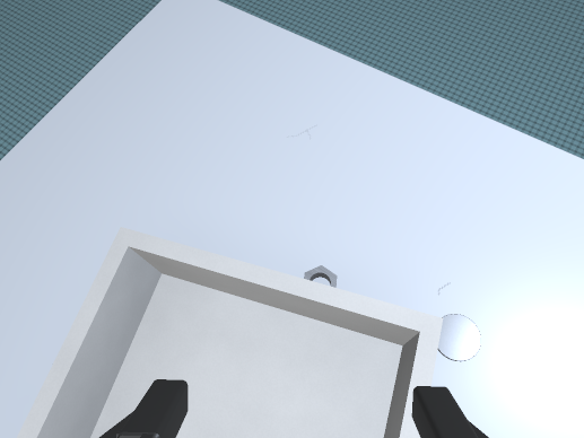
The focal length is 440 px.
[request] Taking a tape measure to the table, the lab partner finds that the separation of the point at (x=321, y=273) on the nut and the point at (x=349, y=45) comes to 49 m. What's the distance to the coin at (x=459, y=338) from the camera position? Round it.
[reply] 8 inches.
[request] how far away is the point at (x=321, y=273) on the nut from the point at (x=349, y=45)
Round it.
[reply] That 49 m doesn't fit this picture. I'd estimate 49 inches.
